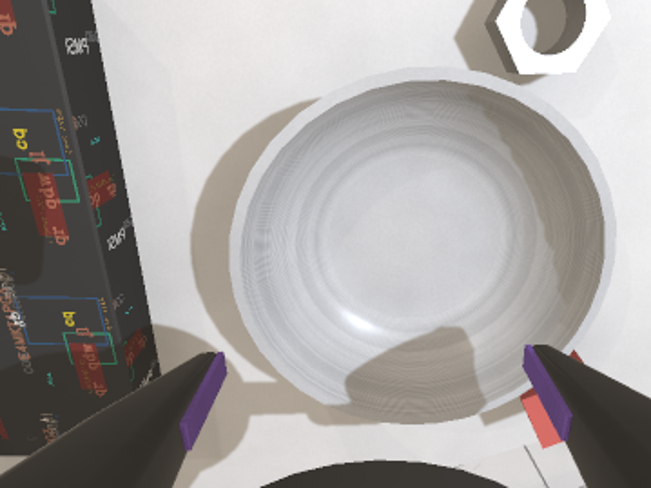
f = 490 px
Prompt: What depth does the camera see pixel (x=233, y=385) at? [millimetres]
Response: ~189 millimetres

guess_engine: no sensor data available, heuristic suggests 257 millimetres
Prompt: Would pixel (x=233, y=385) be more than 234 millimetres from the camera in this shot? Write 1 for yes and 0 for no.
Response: 0

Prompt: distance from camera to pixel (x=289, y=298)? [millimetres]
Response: ~157 millimetres

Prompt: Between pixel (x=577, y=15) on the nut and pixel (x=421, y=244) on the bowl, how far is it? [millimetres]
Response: ~76 millimetres

